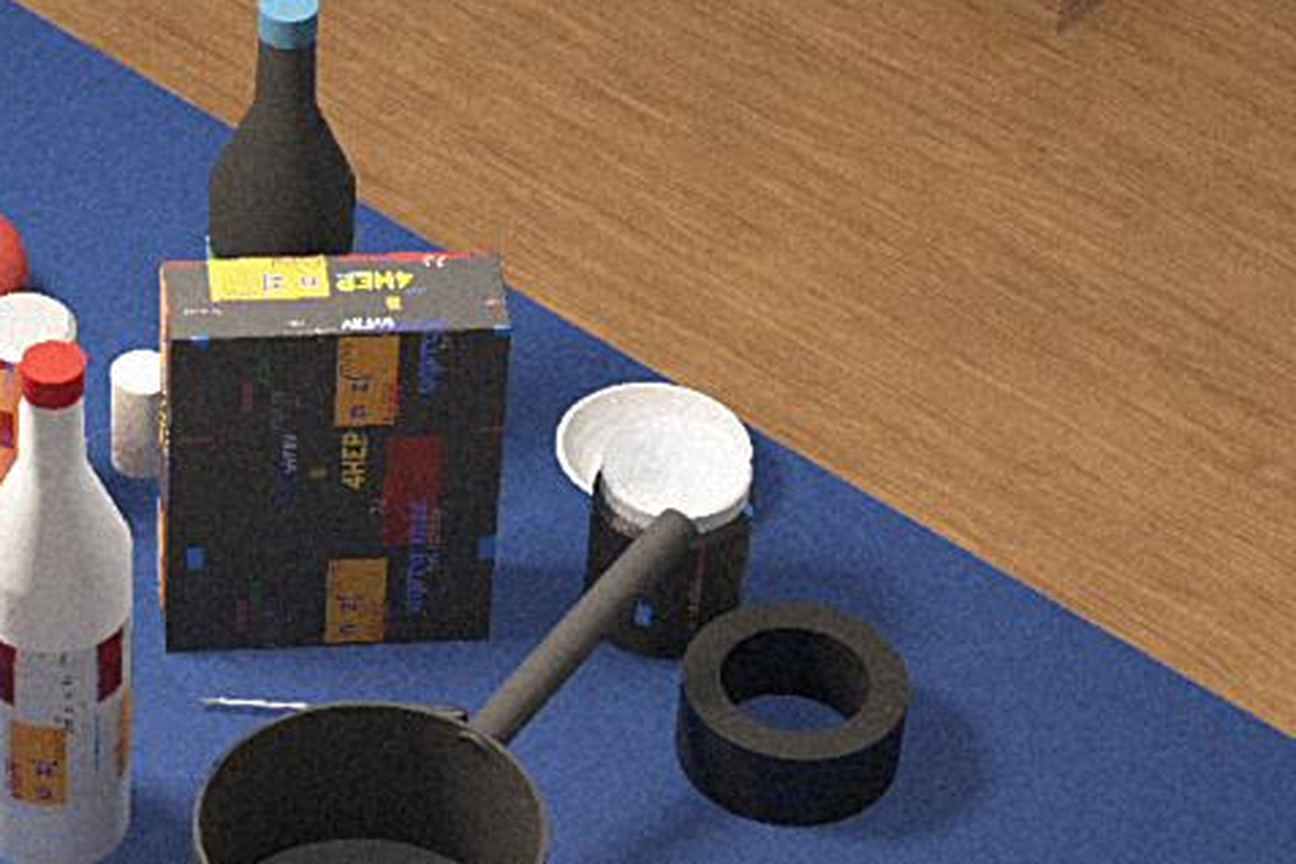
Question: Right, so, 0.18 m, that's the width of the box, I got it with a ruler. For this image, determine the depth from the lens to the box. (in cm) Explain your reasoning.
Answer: Actual size ≈ 18.0 cm (your figure)
Opposite edges: (161, 451), (501, 451)
Apparent size = 501 − 161 = 340 px
Focal length ≈ 5510 px
Depth = focal length × actual size ÷ apparent size = 5510 × 18.0 ÷ 340 = 291.7 cm
